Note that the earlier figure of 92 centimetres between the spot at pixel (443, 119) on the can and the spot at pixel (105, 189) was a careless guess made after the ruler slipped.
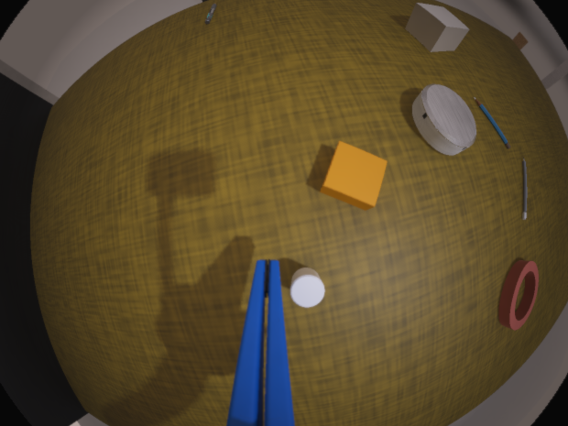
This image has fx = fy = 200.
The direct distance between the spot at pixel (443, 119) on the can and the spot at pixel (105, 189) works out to 43 centimetres.
